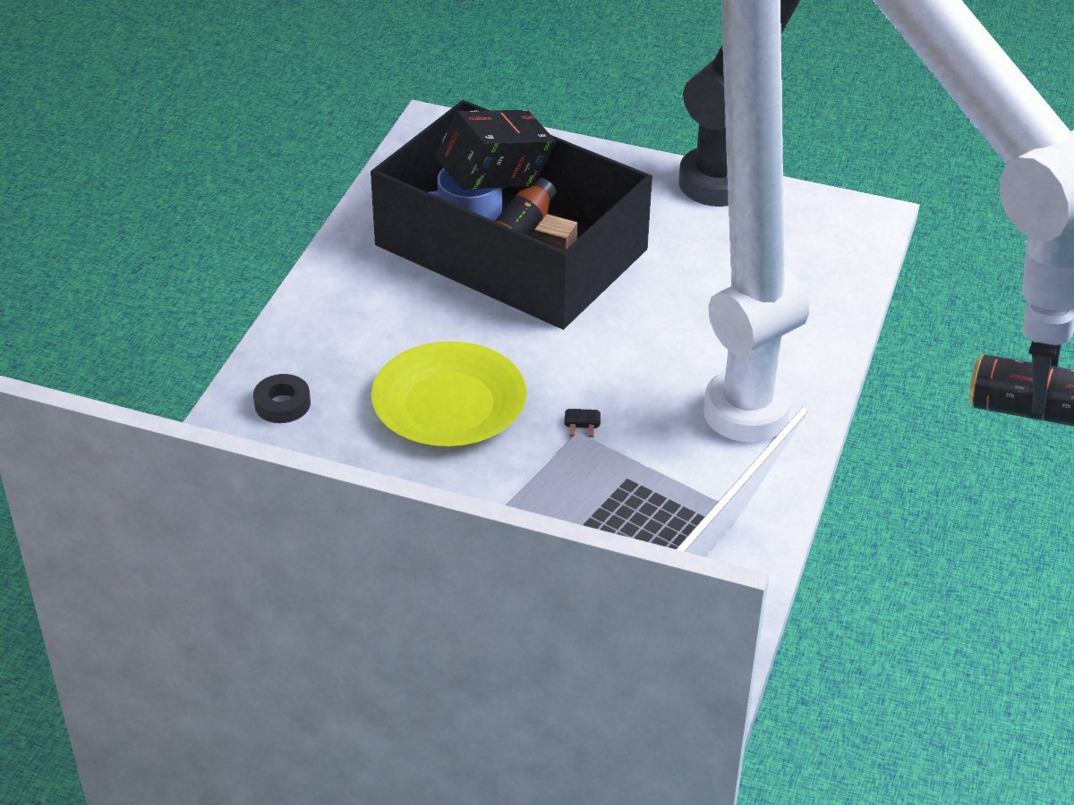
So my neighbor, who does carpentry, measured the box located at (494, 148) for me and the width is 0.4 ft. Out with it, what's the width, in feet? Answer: 0.4 ft
